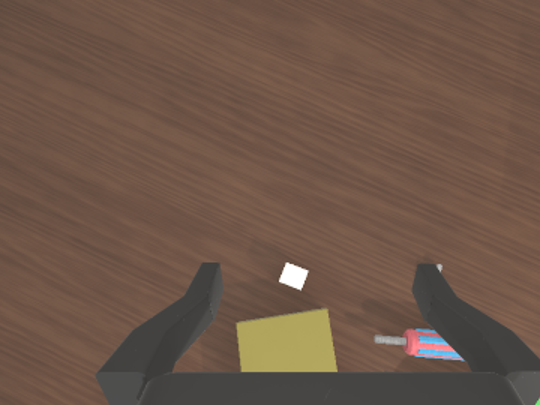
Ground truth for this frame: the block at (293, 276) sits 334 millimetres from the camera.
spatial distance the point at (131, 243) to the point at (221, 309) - 123 millimetres
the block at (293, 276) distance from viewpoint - 334 millimetres
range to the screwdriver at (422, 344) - 298 millimetres
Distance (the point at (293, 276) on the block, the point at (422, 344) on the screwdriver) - 144 millimetres
